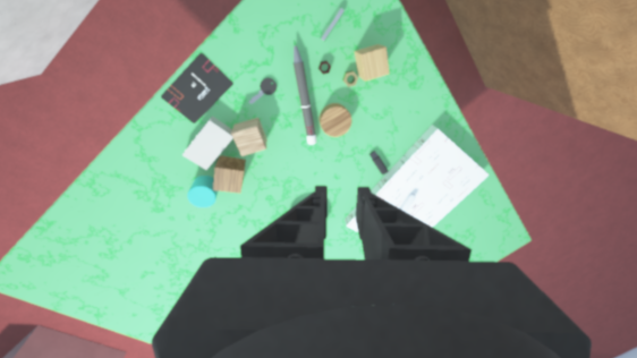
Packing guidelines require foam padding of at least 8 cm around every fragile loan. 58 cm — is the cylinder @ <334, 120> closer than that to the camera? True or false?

True.

